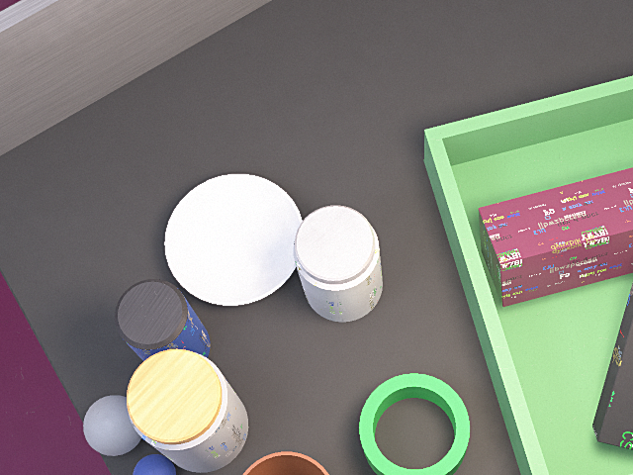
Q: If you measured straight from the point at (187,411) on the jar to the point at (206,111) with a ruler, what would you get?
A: 38.7 cm
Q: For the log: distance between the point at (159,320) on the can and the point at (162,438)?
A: 11.4 cm
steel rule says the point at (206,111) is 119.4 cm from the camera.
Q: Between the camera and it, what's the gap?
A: 119.4 cm
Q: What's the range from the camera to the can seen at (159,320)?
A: 98.7 cm
